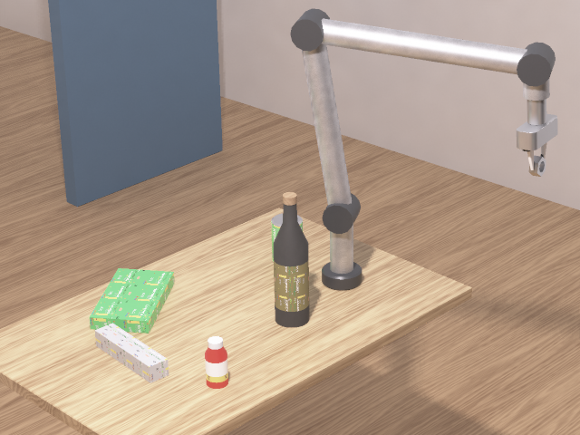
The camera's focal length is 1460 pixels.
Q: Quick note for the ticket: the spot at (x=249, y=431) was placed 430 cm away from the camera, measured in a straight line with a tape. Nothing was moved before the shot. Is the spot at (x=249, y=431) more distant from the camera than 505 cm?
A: no
